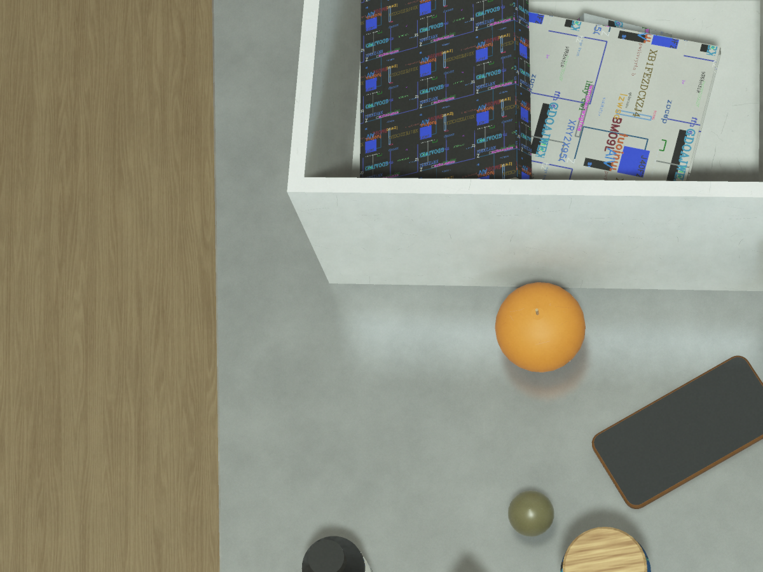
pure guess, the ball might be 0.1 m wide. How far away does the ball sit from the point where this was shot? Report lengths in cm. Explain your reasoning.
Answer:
Real span ≈ 3.9 cm
Edge pixels: (508, 513), (554, 513)
Apparent span = 554 − 508 = 46 px
Focal length ≈ 2110 px
Depth = focal length × real span ÷ apparent span = 2110 × 3.9 ÷ 46 = 178.9 cm
